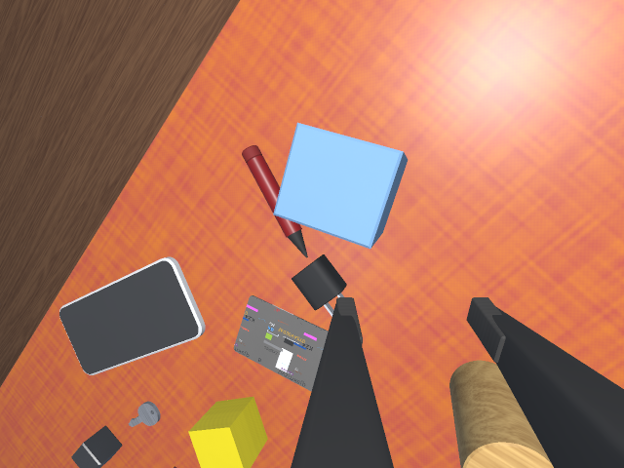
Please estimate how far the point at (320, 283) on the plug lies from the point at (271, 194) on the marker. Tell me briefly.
About 7.2 cm.
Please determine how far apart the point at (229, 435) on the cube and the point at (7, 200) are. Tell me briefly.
Roughly 157.4 cm in a straight line.
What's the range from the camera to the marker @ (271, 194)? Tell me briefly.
24.7 cm.
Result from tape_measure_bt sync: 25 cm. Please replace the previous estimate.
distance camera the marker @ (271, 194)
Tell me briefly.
That's given as 25 cm.
